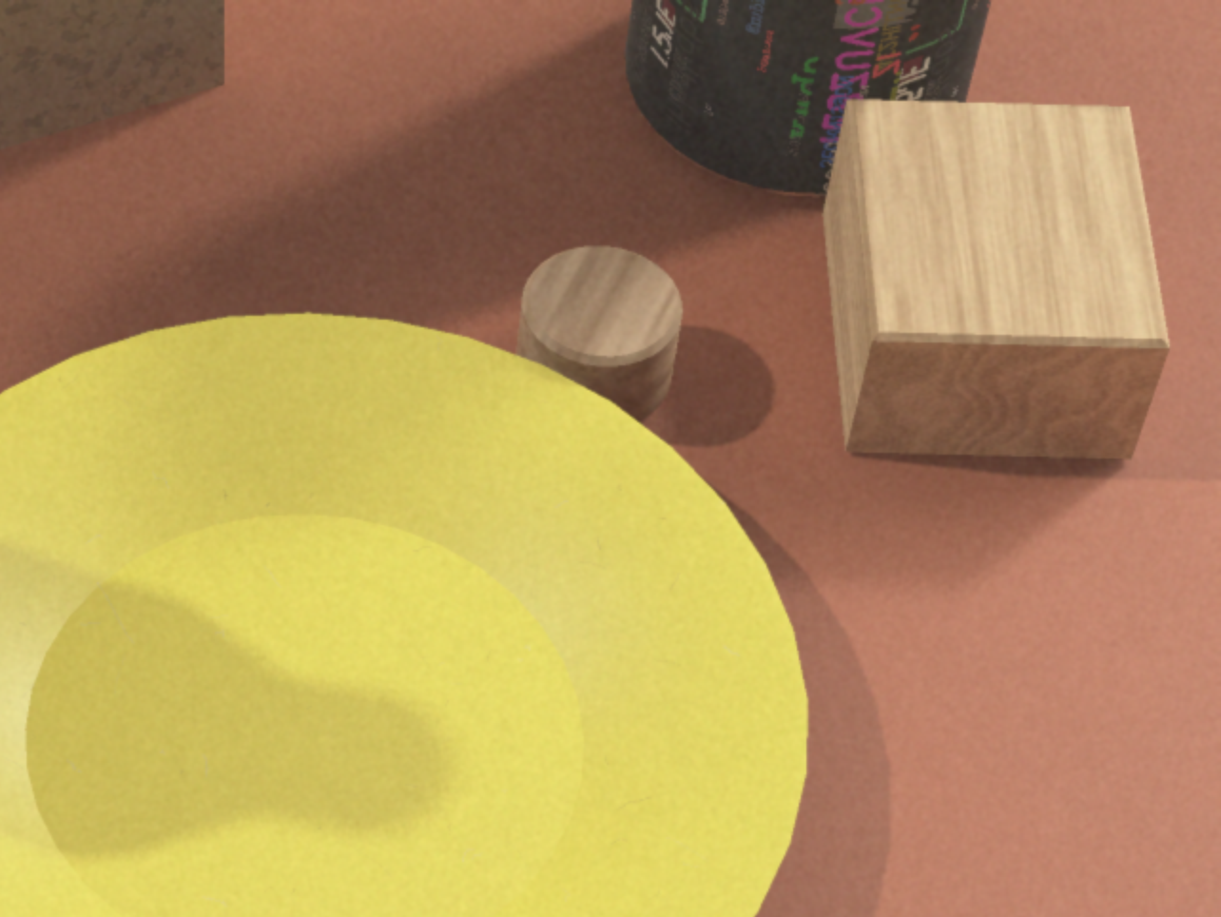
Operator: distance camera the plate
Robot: ~65.7 centimeters.
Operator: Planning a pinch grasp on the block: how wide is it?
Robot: ~6.7 centimeters.
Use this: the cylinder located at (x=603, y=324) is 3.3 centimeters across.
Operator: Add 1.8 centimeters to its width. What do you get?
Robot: 5.1 centimeters.
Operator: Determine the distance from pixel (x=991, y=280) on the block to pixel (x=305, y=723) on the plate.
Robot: ~16 centimeters.
